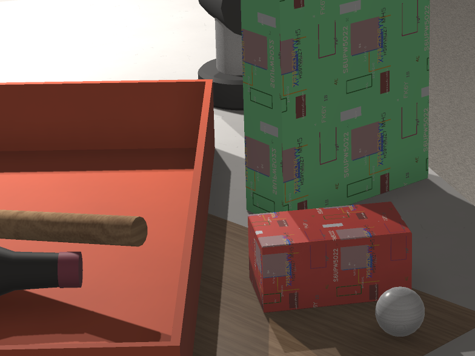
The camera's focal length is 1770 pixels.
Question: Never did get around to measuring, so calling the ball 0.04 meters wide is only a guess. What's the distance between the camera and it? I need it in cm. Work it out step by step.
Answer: Physical size: about 3.9 cm
Endpoints: (375, 311), (424, 311)
Size in the image = 424 - 375 = 49 px
Depth = focal length * physical size / size in the image = 1770 * 3.9 / 49 = 140.9 cm
